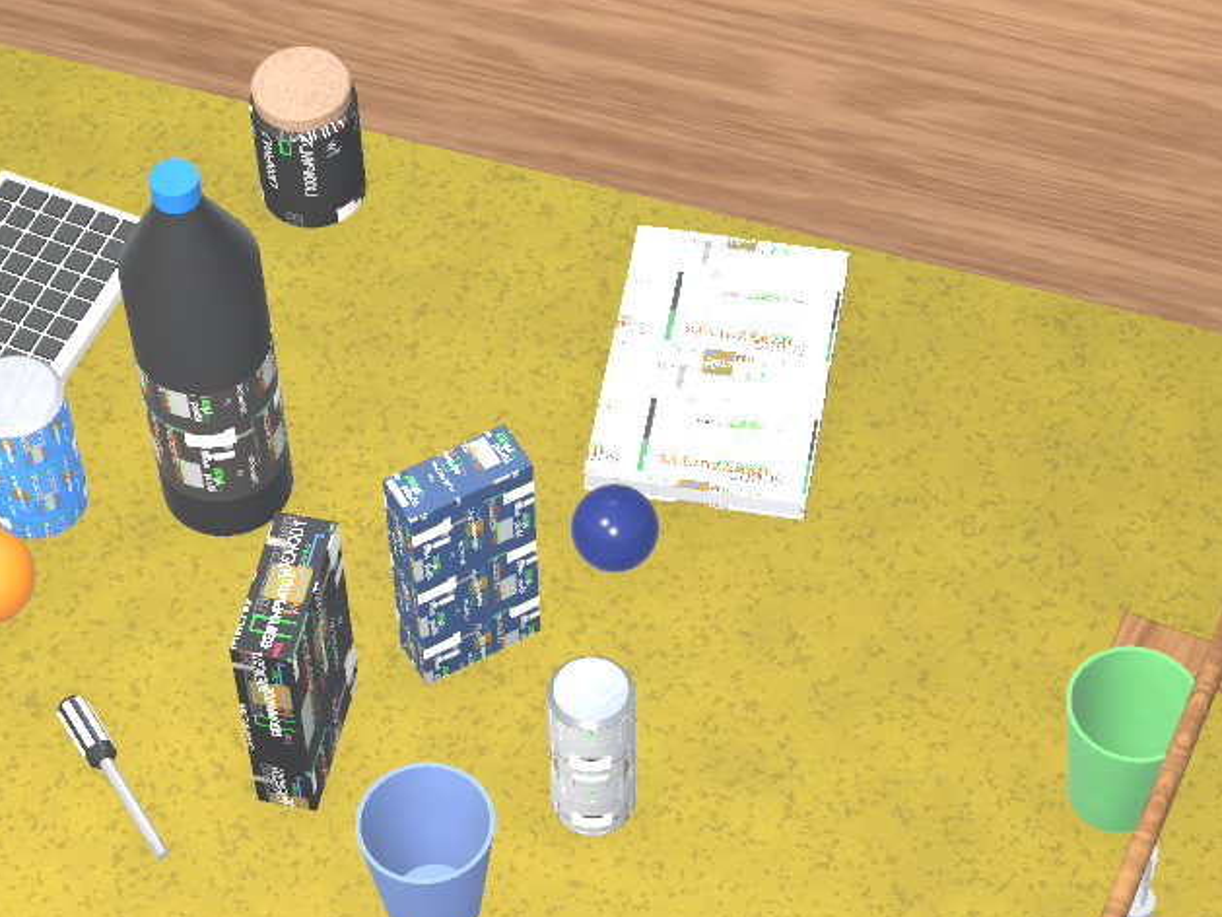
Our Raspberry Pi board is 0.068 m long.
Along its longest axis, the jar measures 0.13 m.
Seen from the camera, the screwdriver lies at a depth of 2.08 m.
